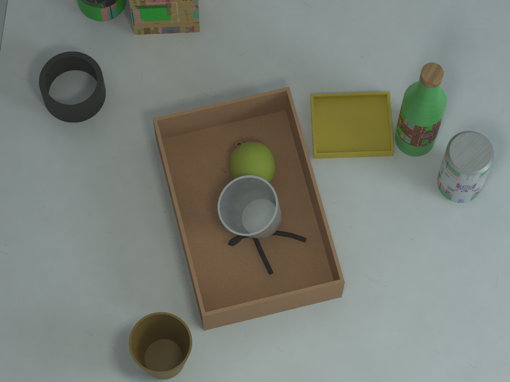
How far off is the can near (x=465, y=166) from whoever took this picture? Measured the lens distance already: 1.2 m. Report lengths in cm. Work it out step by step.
Depth = 120.0 cm (as stated)
There's nothing to calculate: the depth is 120.0 cm.
